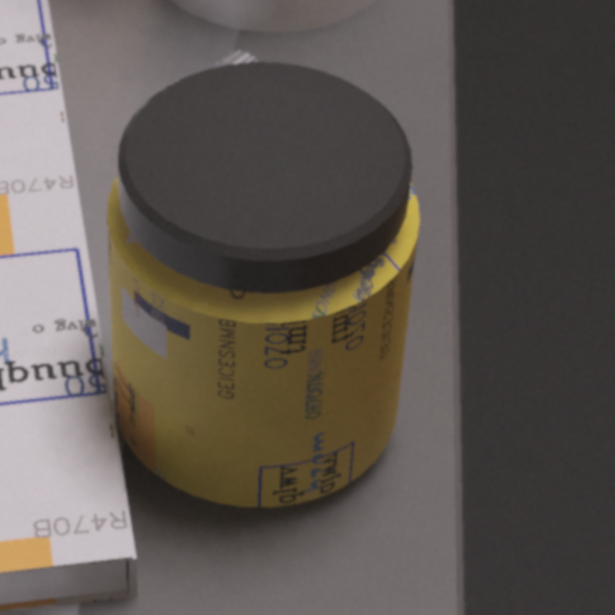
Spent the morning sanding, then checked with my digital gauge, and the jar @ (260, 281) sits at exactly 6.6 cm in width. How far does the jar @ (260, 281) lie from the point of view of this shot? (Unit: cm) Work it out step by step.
Physical size = 6.6 cm (as stated)
Edges: (110, 284), (412, 284)
Apparent size = 412 − 110 = 302 px
Focal length ≈ 2020 px
Distance from the camera = focal length × physical size / apparent size = 2020 × 6.6 / 302 = 44.1 cm
